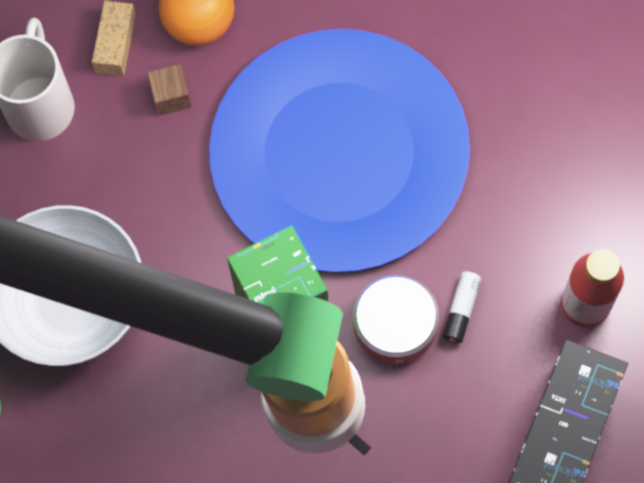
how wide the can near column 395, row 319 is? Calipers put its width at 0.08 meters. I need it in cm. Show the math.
Real size = 8.0 cm (from the question)
Answer: 8.0 cm
